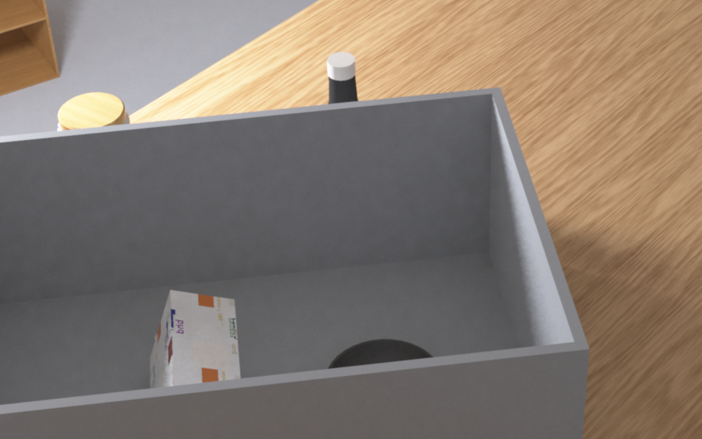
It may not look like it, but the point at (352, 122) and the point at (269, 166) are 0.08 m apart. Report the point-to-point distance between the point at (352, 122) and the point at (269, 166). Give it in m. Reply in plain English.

Straight-line distance, the point at (352, 122) to the point at (269, 166): 0.08 m.

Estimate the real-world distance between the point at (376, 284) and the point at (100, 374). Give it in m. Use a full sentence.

The point at (376, 284) and the point at (100, 374) are 0.25 m apart.

